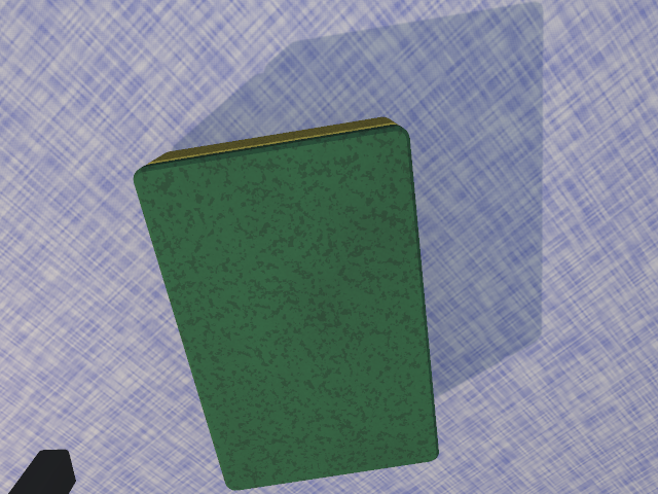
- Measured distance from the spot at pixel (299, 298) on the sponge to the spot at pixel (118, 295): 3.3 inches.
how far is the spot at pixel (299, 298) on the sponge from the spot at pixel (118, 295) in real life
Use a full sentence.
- Measured point to point, the spot at pixel (299, 298) on the sponge and the spot at pixel (118, 295) are 3.3 inches apart.
